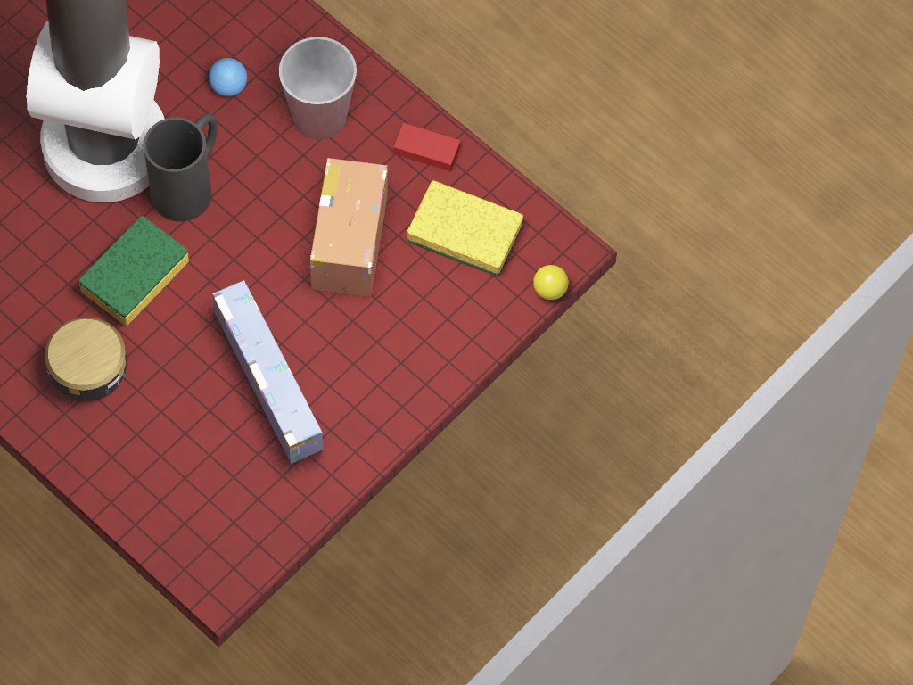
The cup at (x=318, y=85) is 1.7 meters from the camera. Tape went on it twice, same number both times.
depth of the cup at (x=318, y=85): 1.7 meters
